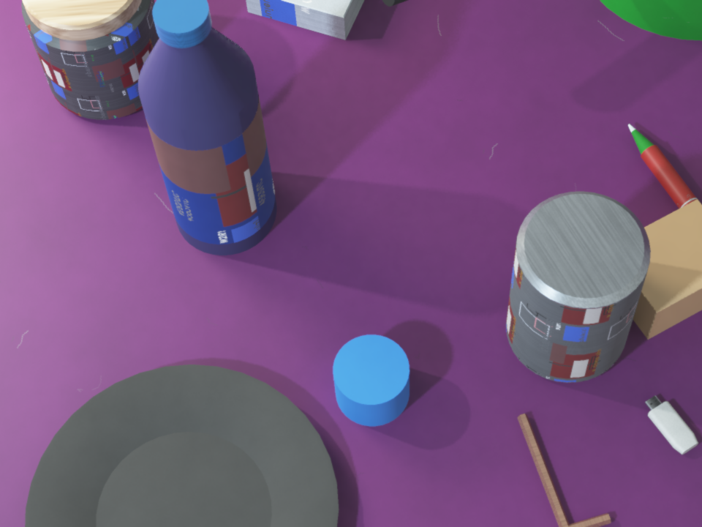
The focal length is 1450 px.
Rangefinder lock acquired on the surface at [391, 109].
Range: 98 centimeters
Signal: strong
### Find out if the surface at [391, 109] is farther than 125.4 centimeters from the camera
no

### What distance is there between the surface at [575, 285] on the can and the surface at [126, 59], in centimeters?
The direct distance between the surface at [575, 285] on the can and the surface at [126, 59] works out to 33.5 centimeters.

